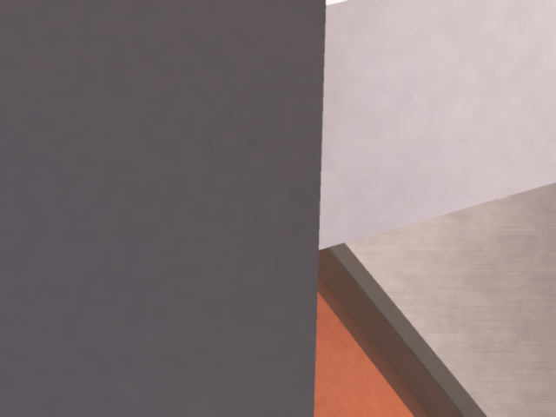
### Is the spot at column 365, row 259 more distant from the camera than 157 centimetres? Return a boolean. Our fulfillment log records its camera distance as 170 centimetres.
true

